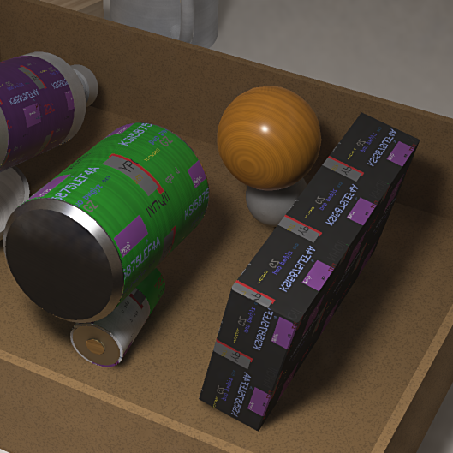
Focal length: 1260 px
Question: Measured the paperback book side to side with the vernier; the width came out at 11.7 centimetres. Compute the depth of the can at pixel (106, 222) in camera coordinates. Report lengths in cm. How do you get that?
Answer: True size ≈ 7.1 cm
Endpoints: (60, 173), (154, 267)
Size in the image = √((154 − 60)² + (267 − 173)²) = 133 px
Distance from the camera = focal length × true size ÷ size in the image = 1260 × 7.1 ÷ 133 = 67.3 cm
